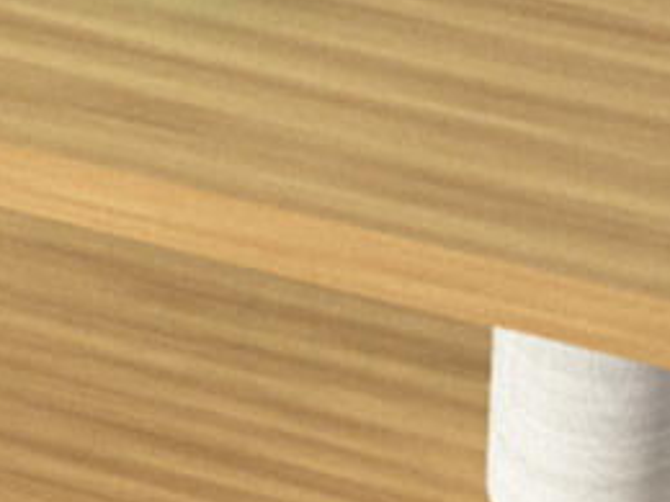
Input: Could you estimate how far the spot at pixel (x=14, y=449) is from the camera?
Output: 67.4 centimeters
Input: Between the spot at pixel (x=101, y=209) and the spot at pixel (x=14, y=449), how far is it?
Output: 18.4 centimeters
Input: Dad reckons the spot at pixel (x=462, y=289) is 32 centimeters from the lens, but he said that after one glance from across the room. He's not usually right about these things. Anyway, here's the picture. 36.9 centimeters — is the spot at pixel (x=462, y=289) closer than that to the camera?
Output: no
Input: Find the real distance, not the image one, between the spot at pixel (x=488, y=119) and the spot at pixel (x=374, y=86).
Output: 2.3 centimeters
